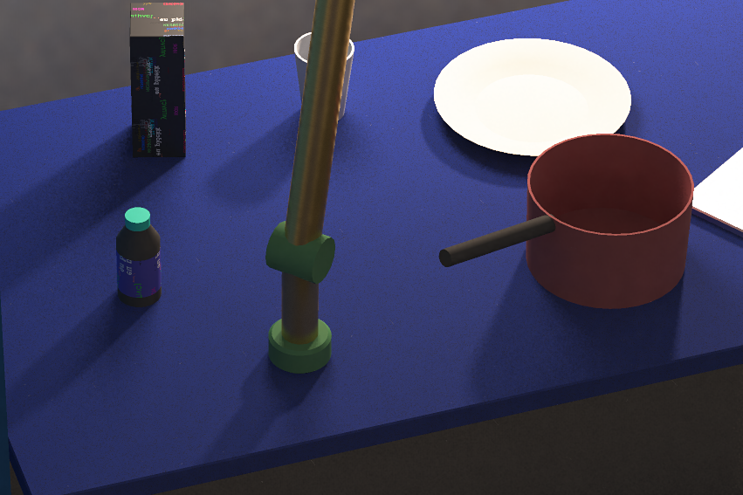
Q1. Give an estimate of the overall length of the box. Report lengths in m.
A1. 0.2 m

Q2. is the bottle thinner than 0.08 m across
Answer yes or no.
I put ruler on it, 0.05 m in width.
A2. yes

